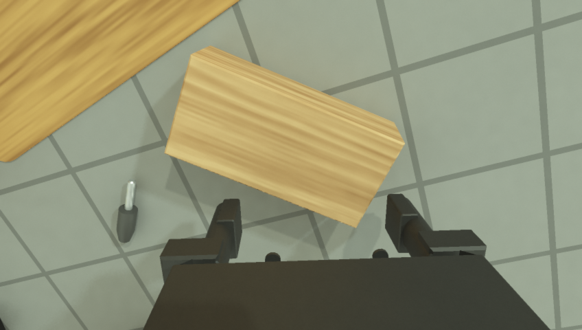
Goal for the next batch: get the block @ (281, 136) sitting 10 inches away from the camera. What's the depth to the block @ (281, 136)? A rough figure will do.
~6 inches
